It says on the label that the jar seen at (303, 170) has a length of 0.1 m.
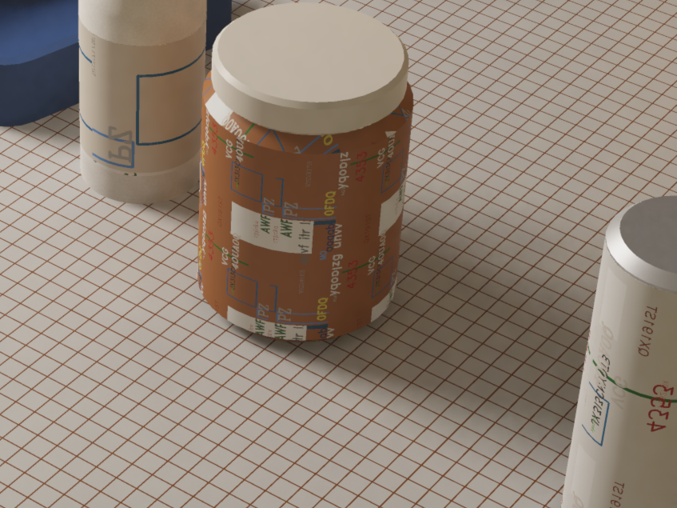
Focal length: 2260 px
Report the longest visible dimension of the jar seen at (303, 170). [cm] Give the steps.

Actual span = 10.0 cm (given)
Answer: 10.0 cm
